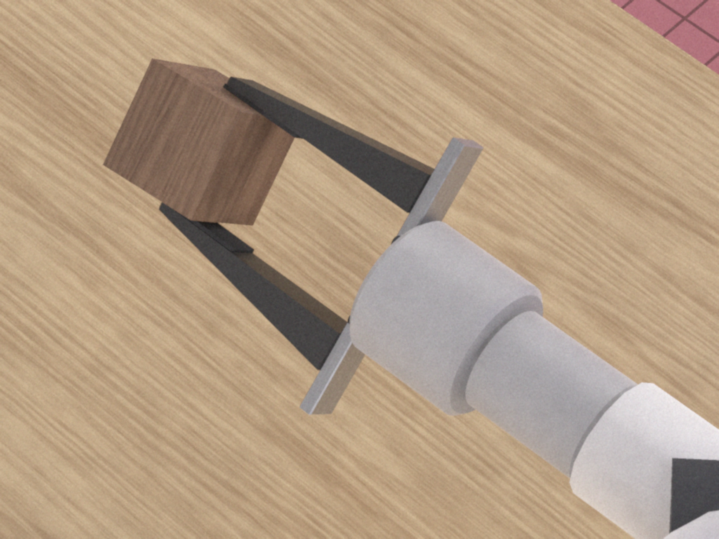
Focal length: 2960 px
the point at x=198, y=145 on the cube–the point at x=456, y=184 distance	103 millimeters.
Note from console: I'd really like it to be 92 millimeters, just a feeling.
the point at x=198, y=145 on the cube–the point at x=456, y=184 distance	103 millimeters.
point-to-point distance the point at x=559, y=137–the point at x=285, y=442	193 millimeters.
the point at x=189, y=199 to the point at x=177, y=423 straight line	108 millimeters.
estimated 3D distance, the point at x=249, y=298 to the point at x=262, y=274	10 millimeters.
